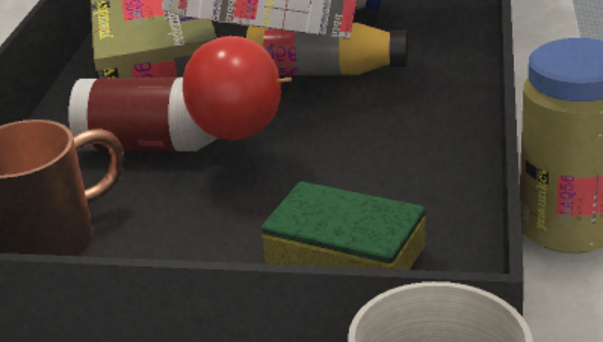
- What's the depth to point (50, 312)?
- 59.8 cm.
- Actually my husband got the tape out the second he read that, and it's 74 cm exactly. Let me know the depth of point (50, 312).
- 74 cm.
